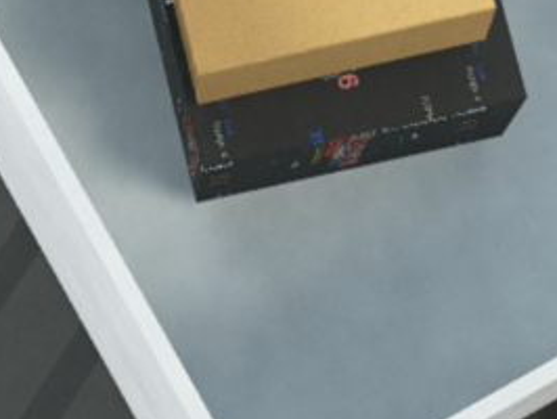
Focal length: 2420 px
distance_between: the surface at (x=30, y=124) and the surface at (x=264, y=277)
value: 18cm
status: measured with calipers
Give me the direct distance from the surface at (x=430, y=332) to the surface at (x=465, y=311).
1.4cm
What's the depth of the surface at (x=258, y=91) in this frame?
74.5cm
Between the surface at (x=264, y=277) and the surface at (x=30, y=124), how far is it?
18cm
